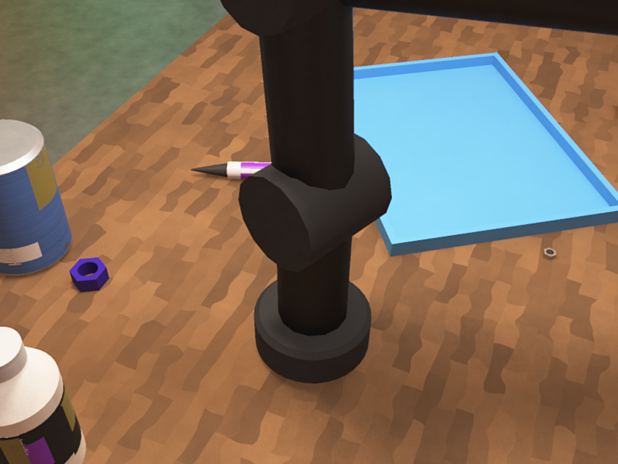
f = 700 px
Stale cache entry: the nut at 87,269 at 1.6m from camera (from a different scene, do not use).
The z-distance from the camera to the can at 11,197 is 0.531m.
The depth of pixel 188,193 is 0.668m.
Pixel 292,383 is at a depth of 0.509m.
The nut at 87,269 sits 0.584m from the camera.
